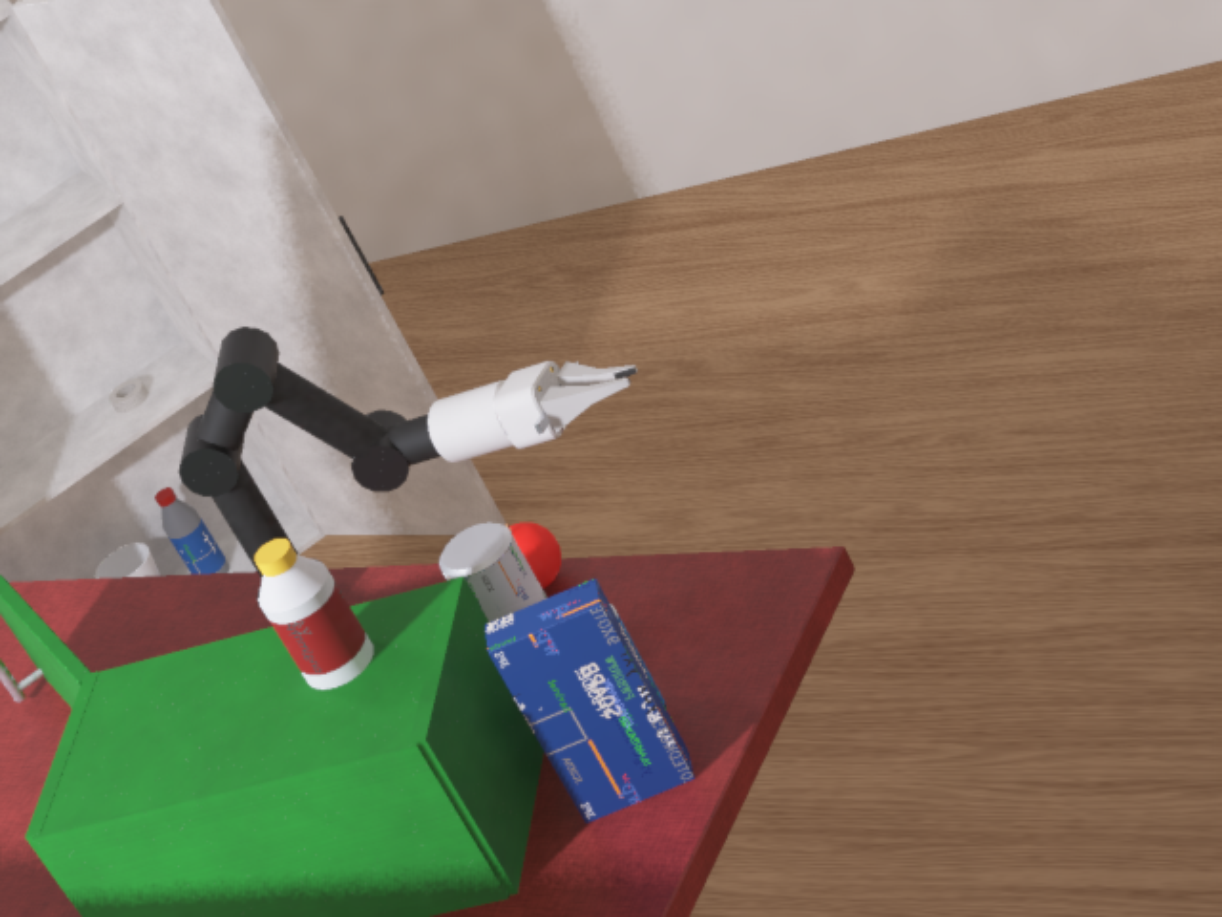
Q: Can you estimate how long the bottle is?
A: It's 0.4 ft long.
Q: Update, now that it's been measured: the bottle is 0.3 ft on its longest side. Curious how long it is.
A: Using the given value, 0.3 ft.
